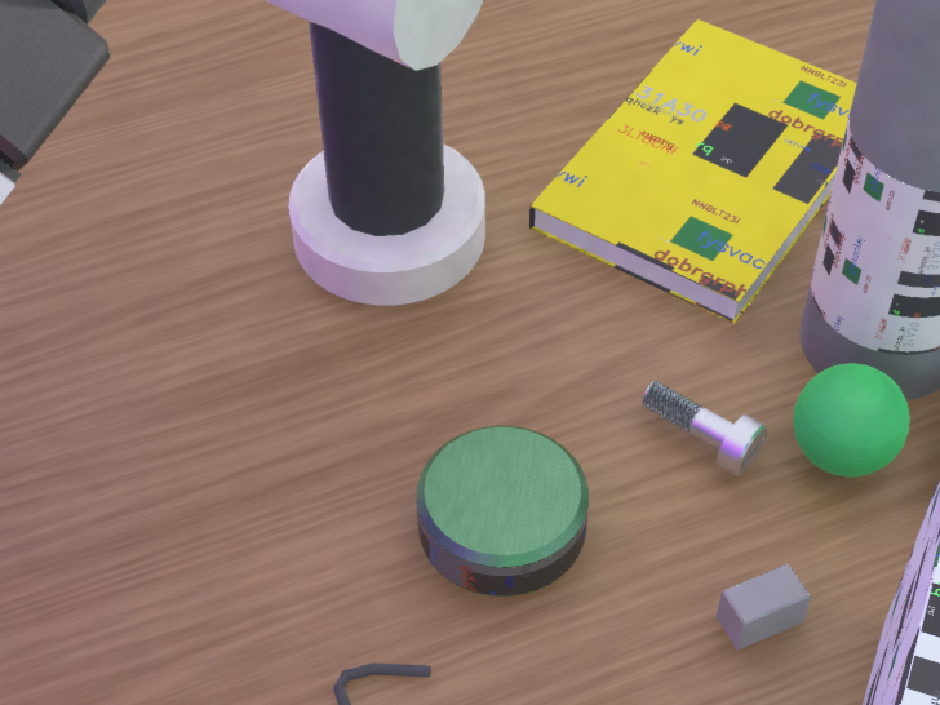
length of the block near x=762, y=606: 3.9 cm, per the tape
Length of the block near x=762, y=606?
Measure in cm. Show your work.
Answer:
Real span ≈ 3.9 cm (from the question)
Answer: 3.9 cm
